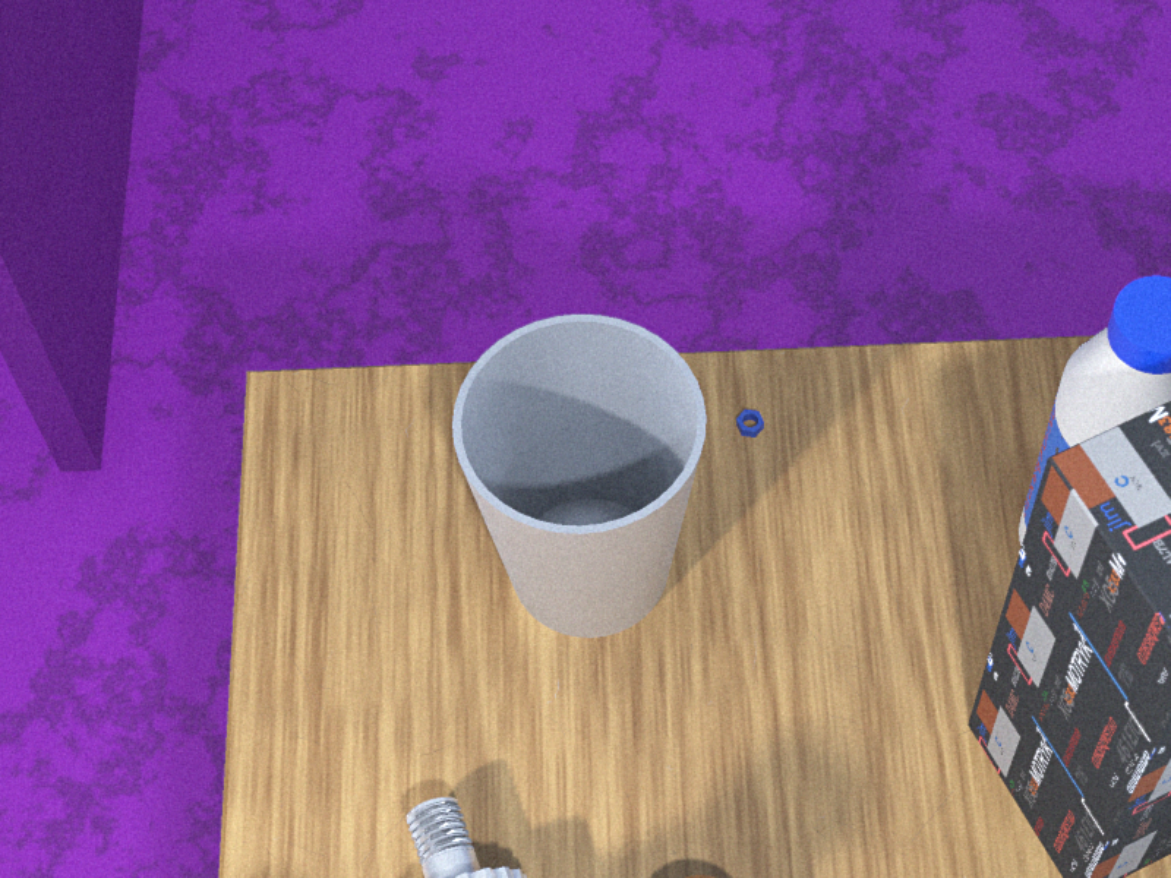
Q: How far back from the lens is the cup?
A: 84.8 cm
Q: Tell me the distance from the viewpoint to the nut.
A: 88.5 cm
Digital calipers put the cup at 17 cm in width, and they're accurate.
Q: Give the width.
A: 17 cm
